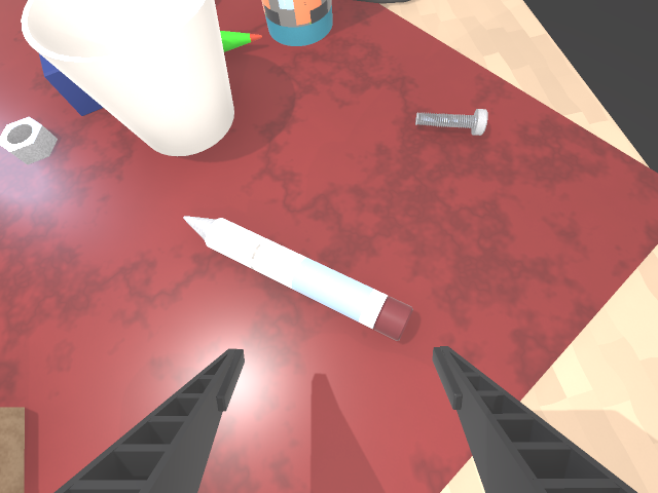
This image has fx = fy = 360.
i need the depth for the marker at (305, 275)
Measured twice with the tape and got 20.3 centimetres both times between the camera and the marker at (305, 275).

20.3 centimetres.

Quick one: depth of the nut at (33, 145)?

It's 26.7 centimetres away.

